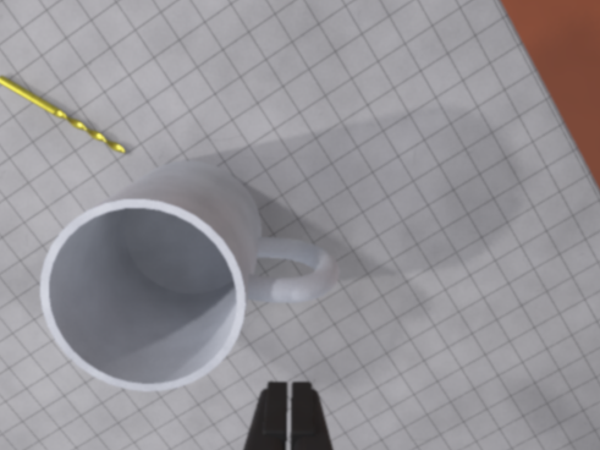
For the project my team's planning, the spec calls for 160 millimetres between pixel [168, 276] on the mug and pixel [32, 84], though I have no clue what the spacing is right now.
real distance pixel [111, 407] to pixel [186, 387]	45 millimetres
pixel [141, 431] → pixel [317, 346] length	113 millimetres
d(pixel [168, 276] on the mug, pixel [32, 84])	116 millimetres
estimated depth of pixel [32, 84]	272 millimetres
